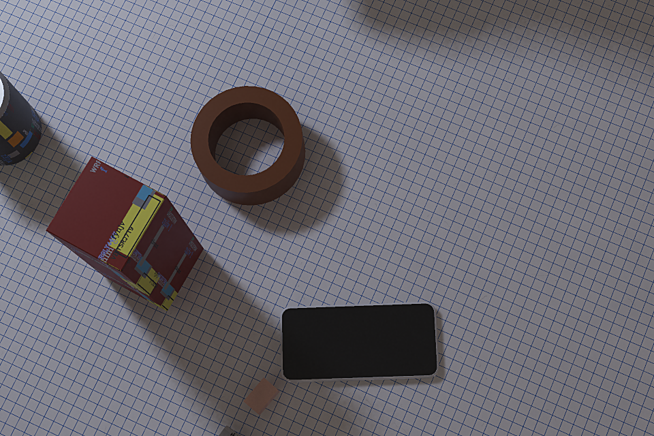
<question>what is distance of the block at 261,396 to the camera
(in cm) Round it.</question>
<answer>102 centimetres.</answer>
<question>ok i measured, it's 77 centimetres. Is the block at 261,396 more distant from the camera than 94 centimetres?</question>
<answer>No.</answer>
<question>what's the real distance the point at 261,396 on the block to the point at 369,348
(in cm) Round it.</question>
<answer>9 centimetres.</answer>
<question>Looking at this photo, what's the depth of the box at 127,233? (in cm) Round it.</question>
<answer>66 centimetres.</answer>
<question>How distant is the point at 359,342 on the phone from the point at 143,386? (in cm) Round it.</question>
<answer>16 centimetres.</answer>
